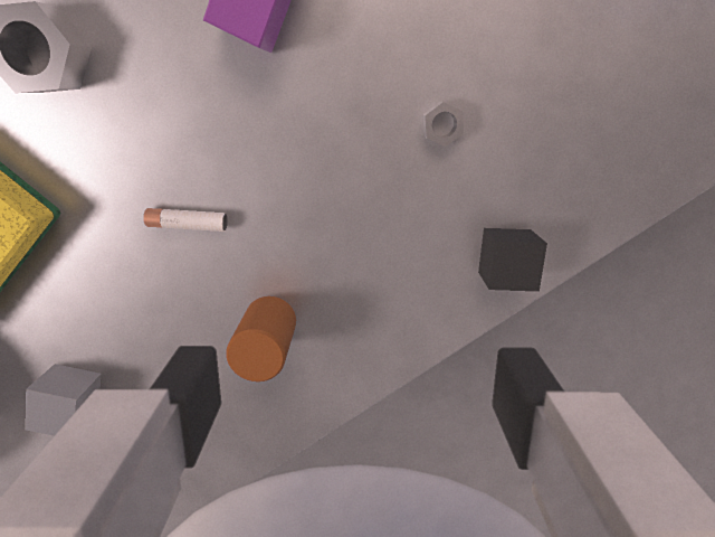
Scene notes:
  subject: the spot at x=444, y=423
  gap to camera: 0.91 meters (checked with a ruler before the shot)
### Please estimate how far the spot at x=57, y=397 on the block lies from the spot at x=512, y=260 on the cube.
0.198 meters

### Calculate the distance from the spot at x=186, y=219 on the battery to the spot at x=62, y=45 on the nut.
0.072 meters

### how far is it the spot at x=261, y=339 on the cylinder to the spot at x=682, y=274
0.833 meters

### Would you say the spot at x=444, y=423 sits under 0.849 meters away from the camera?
No

